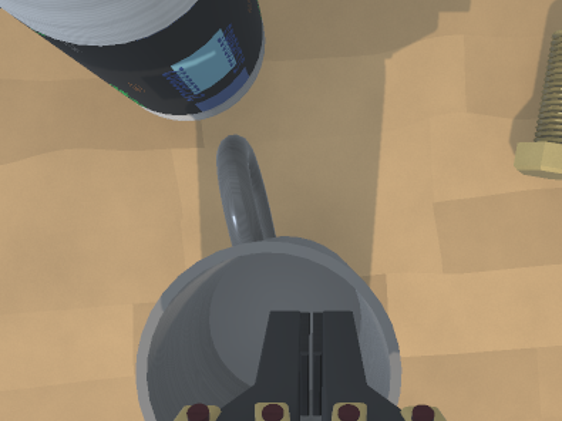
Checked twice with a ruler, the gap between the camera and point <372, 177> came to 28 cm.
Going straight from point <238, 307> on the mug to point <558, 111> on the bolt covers 15 cm.
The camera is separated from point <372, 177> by 28 cm.
